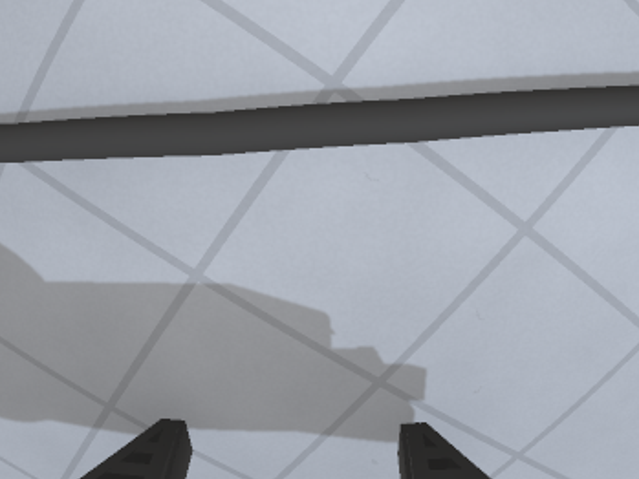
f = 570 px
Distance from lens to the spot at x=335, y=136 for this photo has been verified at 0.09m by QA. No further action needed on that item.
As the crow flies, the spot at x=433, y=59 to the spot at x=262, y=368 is 0.07m.
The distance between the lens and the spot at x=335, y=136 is 0.09m.
